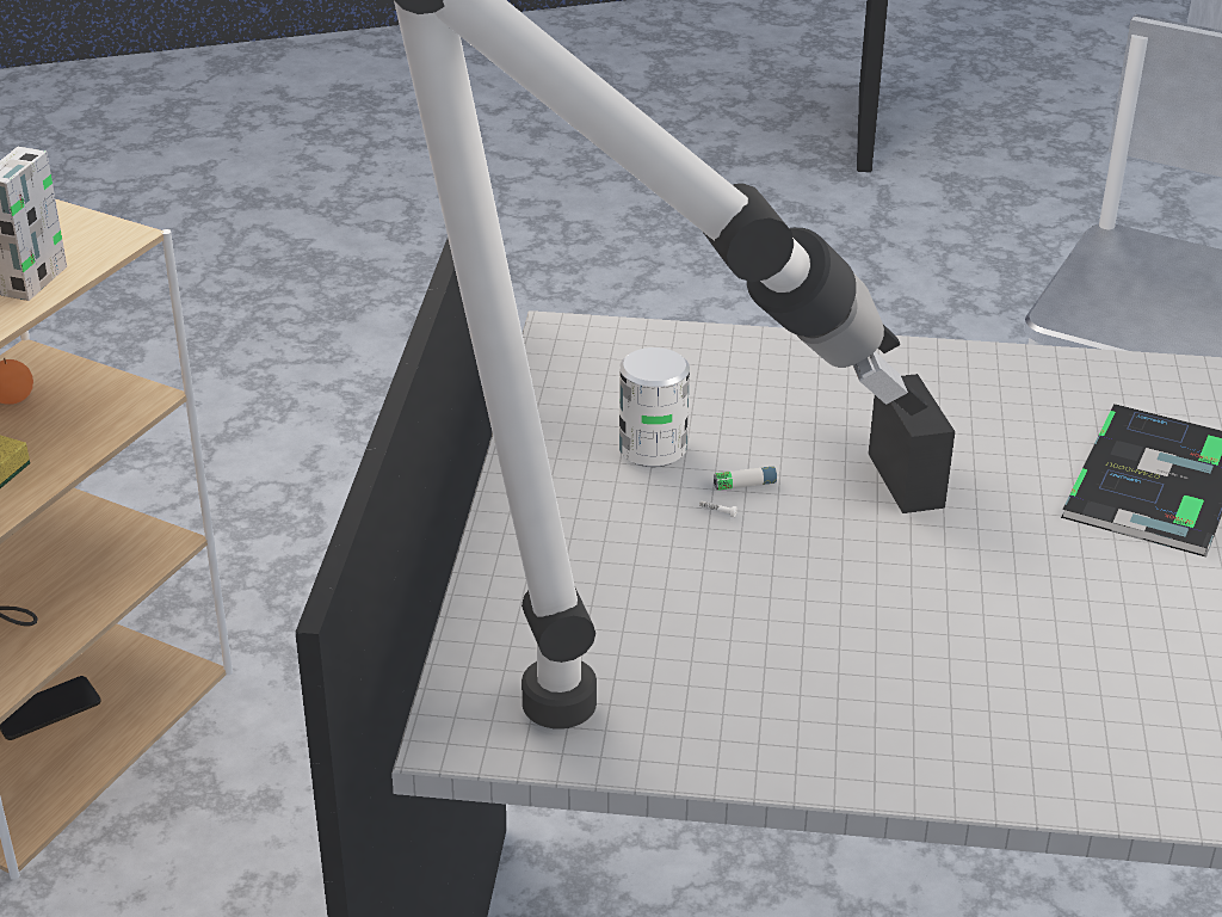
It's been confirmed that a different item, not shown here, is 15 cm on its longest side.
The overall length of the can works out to 13 cm.
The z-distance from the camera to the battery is 203 cm.
